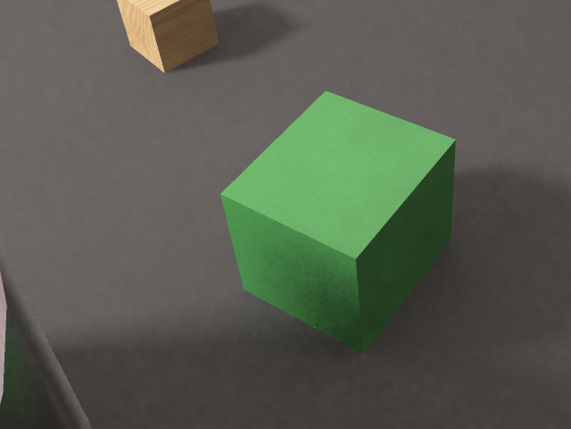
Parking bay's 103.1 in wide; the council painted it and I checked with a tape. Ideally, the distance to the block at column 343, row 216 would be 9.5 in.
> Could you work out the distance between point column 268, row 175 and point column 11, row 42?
7 in.
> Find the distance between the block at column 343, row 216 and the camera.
7.8 in.
